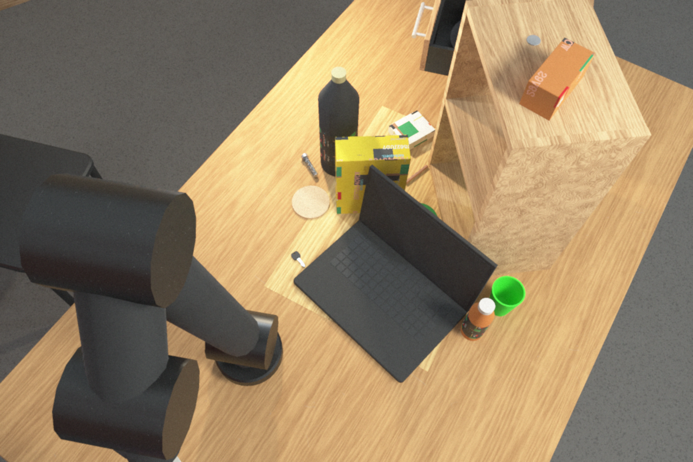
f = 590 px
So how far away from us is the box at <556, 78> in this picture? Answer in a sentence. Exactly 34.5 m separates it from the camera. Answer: About 34.5 inches, going by the photo. Is 34.5 m a typo?
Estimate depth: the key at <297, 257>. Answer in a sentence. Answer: I'd estimate 52.3 inches.
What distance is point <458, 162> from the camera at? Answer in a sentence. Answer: The depth is 56.8 inches.
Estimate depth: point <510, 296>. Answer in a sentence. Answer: That's 50 inches.
